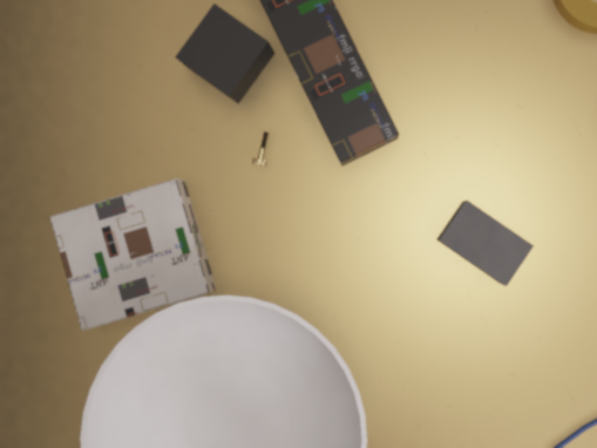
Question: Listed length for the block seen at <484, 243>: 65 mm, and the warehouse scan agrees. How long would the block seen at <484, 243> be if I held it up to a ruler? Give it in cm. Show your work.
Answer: Actual span = 6.5 cm (from the question)
No estimate is needed, so the answer is 6.5 cm.
